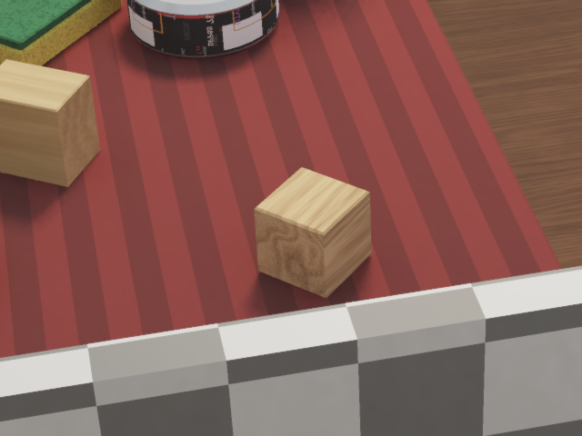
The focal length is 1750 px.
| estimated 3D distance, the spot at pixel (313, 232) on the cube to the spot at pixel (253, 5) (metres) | 0.219 |
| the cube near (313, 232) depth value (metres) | 0.777 |
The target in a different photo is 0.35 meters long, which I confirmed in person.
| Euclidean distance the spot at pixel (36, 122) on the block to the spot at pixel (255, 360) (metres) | 0.294 |
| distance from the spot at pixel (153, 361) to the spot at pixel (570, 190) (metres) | 1.401 |
